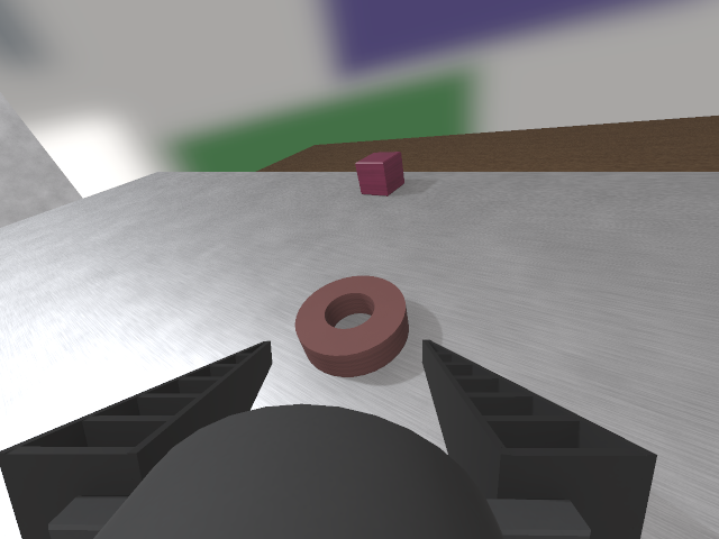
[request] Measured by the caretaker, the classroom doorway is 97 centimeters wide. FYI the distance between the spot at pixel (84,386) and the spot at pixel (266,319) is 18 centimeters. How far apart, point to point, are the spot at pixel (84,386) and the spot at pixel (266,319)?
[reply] 18 centimeters
